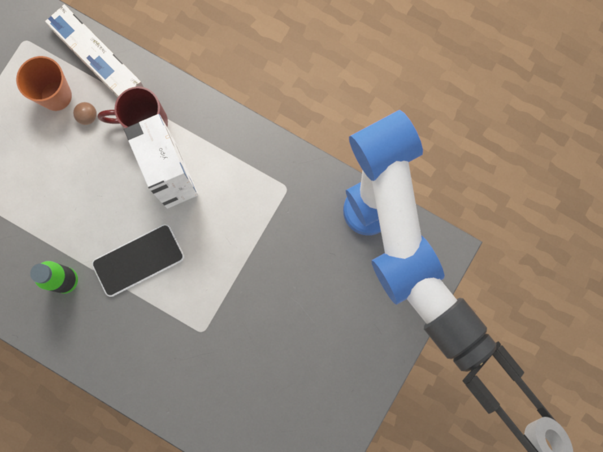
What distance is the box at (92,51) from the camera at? Approx. 1361 millimetres.
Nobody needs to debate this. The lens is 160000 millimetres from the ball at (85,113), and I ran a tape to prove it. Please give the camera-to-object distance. About 1344 millimetres, going by the photo. Is 160000 millimetres a typo?
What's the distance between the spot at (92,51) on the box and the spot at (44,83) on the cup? Approx. 105 millimetres.
